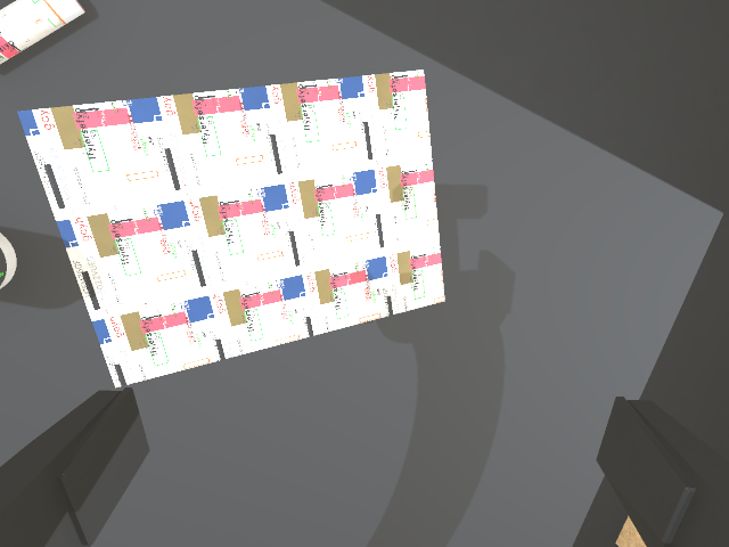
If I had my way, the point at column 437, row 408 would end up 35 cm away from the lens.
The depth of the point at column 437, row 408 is 45 cm.
